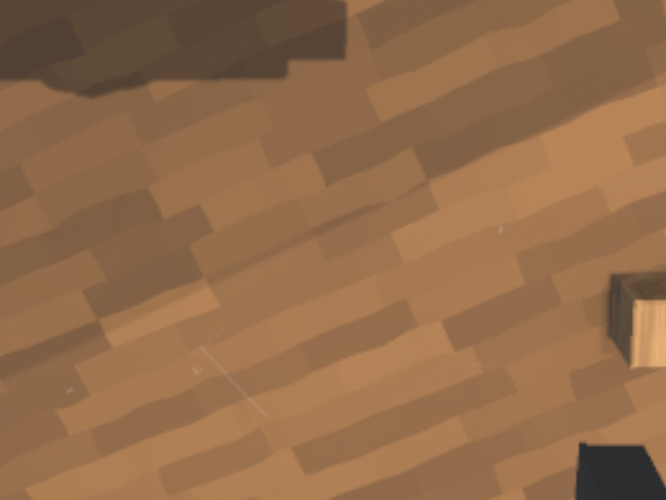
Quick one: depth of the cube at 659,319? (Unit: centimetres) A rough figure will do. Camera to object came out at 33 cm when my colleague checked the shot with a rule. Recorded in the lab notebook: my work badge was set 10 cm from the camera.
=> 33 cm
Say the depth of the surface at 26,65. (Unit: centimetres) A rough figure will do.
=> 32 cm
